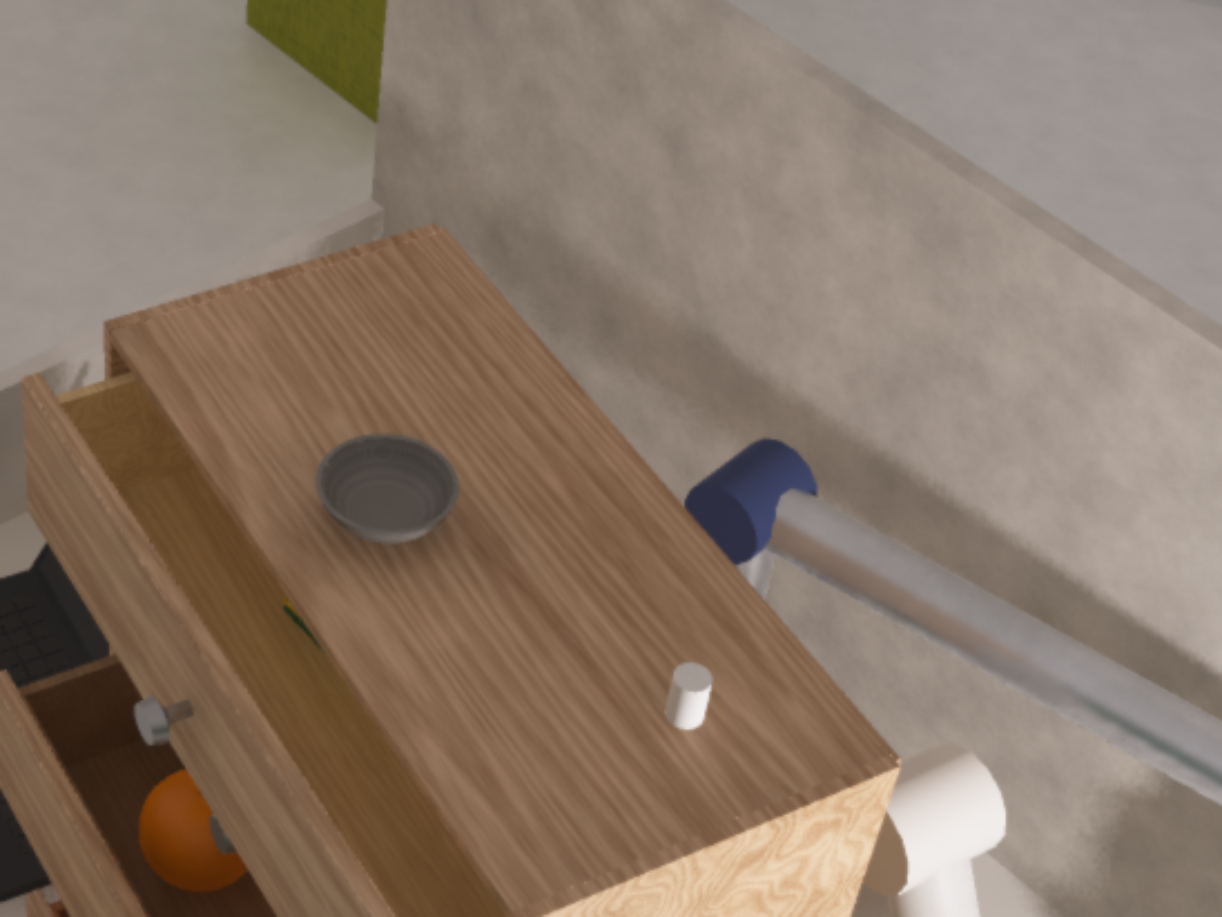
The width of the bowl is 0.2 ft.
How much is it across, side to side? 0.2 ft
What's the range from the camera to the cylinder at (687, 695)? Depth: 3.7 ft.
